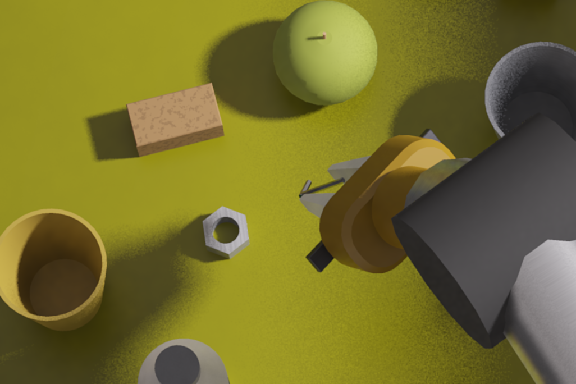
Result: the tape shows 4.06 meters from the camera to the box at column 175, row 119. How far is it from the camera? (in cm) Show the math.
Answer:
Depth = 406.0 cm (from the question)
No estimate is needed, so the answer is 406.0 cm.
